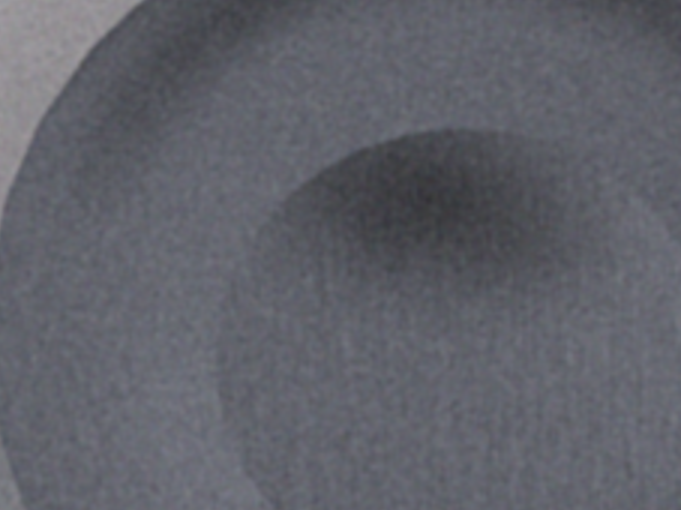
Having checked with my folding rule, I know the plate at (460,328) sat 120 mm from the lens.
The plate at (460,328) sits 120 mm from the camera.
